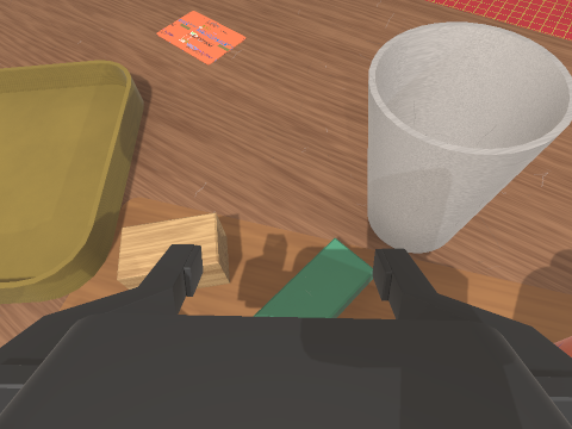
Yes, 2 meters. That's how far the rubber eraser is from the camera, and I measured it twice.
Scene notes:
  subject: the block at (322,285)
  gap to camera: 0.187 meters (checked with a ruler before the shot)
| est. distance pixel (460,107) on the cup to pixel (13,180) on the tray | 0.283 meters |
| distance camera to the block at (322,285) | 0.187 meters |
